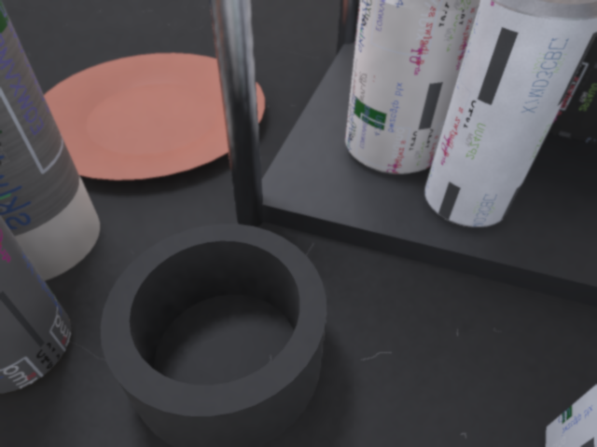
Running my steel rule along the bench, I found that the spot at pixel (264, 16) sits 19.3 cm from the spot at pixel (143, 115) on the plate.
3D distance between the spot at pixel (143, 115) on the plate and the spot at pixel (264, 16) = 19.3 cm.
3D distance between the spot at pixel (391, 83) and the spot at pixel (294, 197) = 7.3 cm.
